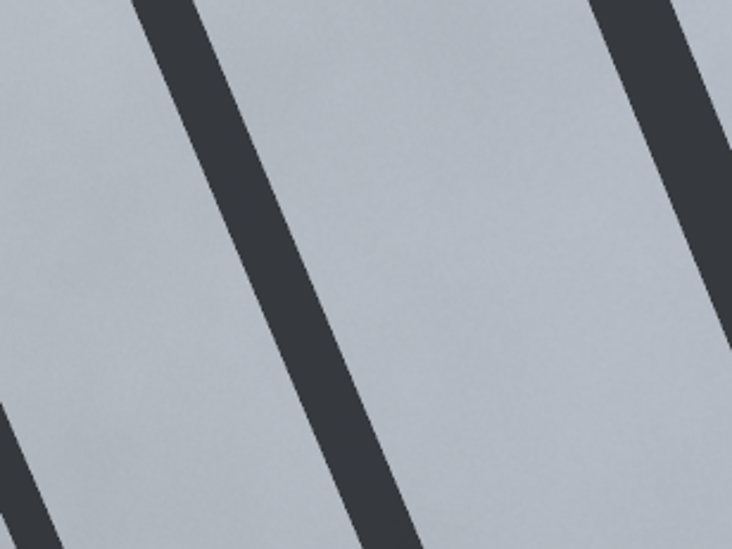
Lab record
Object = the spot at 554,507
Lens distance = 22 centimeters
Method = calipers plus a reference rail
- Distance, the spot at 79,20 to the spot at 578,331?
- 9.9 centimeters
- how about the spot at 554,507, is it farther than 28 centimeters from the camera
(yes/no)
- no
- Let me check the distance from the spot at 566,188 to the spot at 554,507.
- 5.1 centimeters
